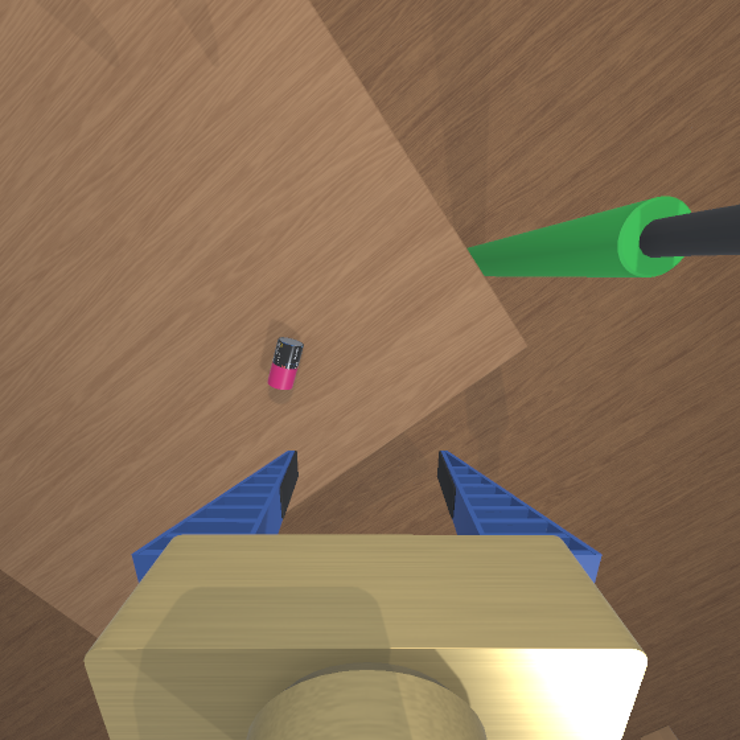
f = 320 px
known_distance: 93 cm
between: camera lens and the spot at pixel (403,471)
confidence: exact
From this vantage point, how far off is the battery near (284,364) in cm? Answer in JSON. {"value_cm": 29.6}
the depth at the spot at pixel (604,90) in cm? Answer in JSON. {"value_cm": 68}
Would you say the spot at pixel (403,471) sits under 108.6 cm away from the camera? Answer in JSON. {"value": true}
